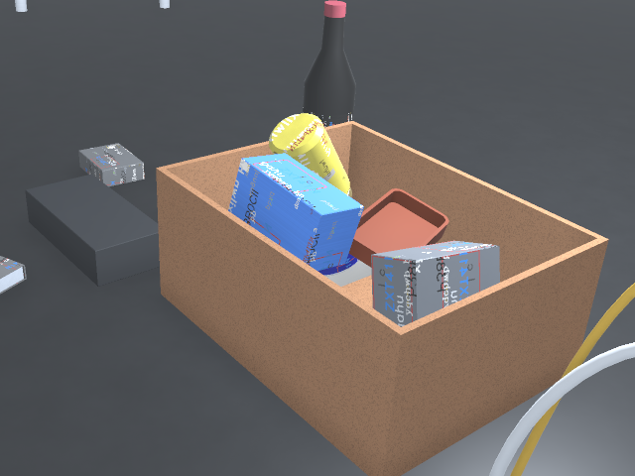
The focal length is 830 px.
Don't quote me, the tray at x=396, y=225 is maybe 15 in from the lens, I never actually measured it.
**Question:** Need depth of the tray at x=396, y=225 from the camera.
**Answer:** 37.6 in.

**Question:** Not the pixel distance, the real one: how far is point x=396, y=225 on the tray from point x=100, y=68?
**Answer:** 42.4 in.

